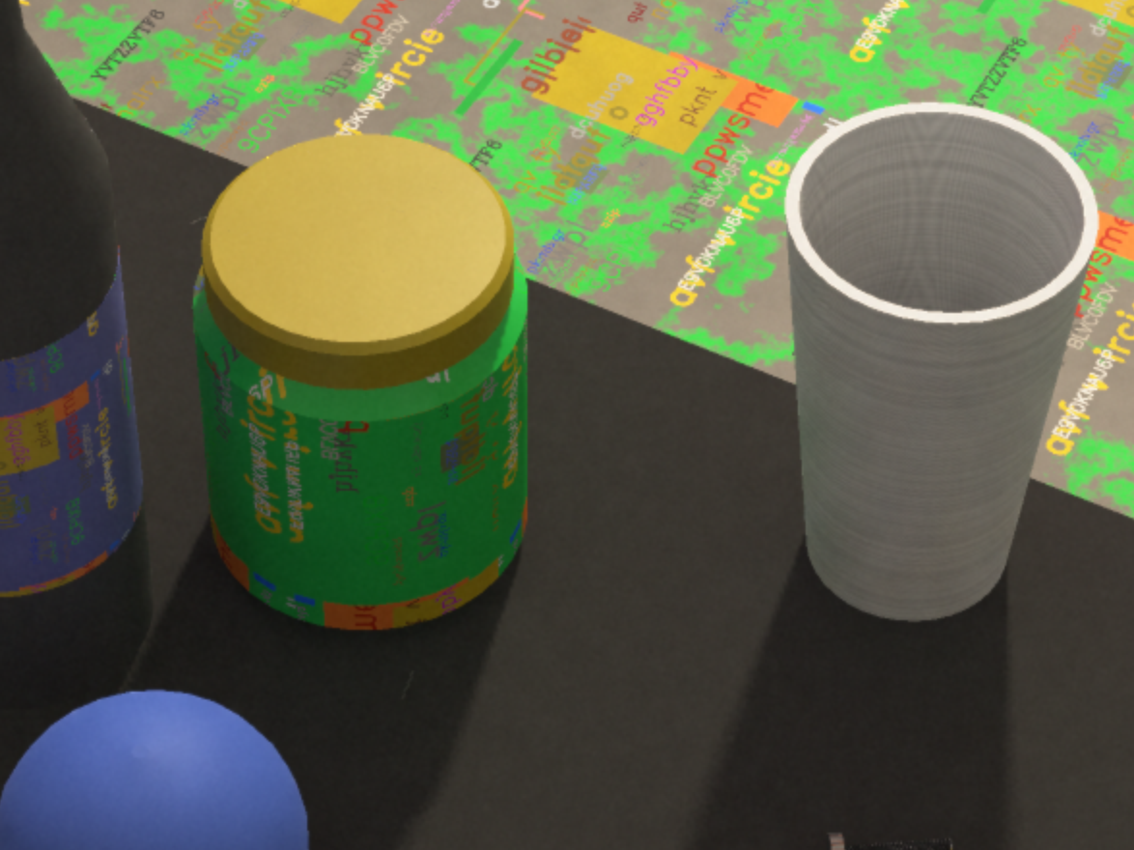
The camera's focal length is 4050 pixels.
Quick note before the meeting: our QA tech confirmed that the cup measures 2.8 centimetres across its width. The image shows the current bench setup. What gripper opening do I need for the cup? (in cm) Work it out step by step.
Real span ≈ 2.8 cm (as stated)
There's nothing to calculate: the width is 2.8 cm.
